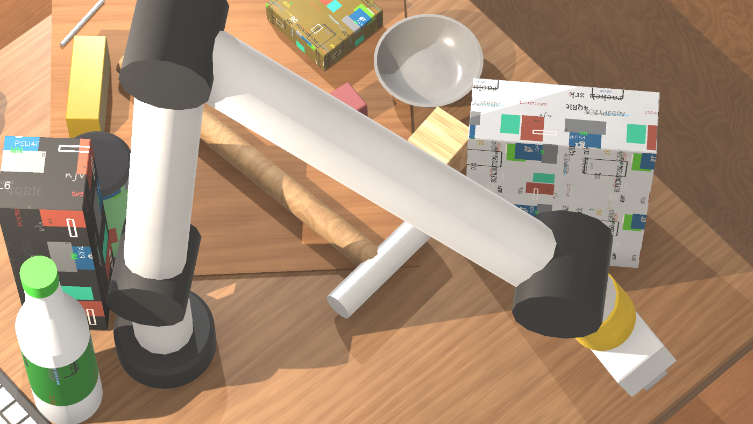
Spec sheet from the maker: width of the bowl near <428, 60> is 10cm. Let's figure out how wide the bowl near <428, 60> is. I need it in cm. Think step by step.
Physical size = 10.0 cm, as given
So the width is 10.0 cm.
